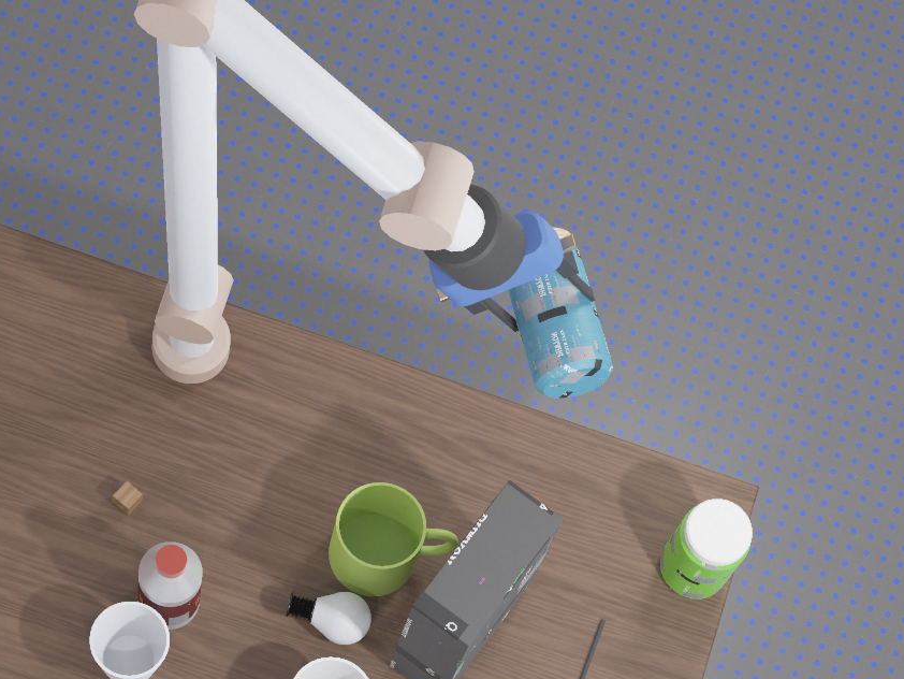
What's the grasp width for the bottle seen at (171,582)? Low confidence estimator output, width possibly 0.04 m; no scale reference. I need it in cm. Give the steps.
Distance from the camera ≈ 250.0 cm
Opposite edges: (138, 582), (199, 588)
Span in pixels = √((199 − 138)² + (588 − 582)²) = 61 px
Focal length ≈ 2600 px
Physical span = distance from the camera × span in pixels ÷ focal length = 250.0 × 61 ÷ 2600 = 5.9 cm
